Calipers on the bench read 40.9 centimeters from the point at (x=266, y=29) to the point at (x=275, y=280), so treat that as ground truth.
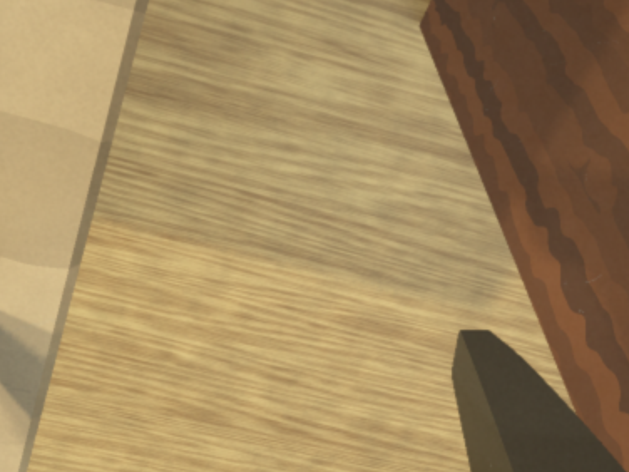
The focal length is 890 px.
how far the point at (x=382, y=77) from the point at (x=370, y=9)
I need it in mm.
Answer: 97 mm.
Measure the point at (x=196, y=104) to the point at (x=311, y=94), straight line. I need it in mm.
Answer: 153 mm.
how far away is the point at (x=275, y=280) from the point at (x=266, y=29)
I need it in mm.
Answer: 409 mm.
